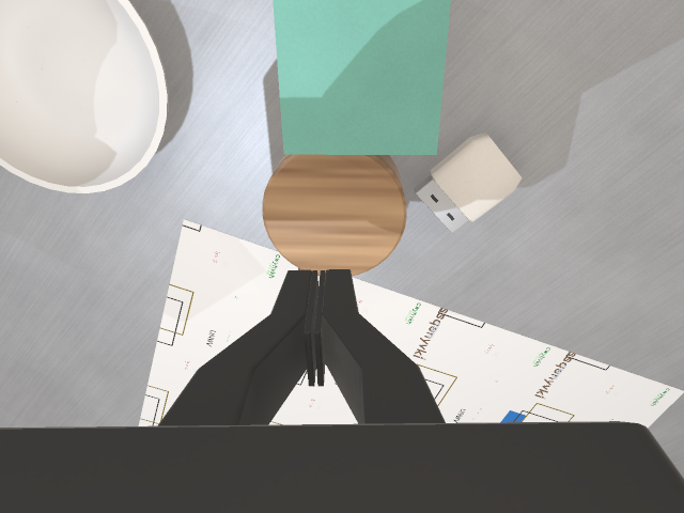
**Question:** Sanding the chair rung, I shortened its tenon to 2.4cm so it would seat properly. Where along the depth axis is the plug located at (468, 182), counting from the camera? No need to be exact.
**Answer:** approx. 20cm

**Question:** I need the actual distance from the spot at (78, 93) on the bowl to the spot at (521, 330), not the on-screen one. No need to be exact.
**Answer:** approx. 24cm

